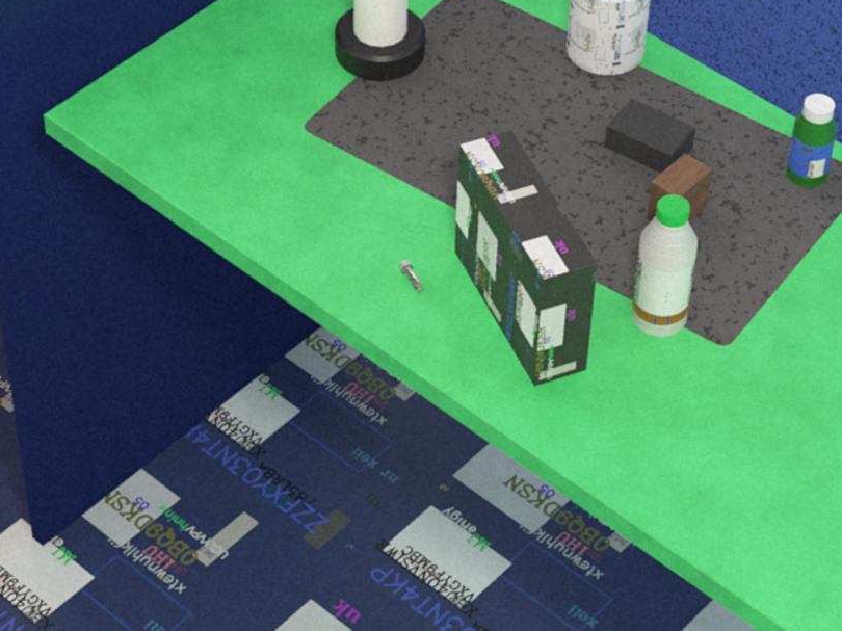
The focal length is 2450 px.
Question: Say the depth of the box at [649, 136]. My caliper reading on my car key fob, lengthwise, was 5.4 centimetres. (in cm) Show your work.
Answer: Actual size: about 8.5 cm
Opposite edges: (612, 119), (687, 154)
Size in pixels = sqrt((687 - 612)^2 + (154 - 119)^2) = 83 px
Distance from the camera = focal length * actual size / size in pixels = 2450 * 8.5 / 83 = 250.9 cm
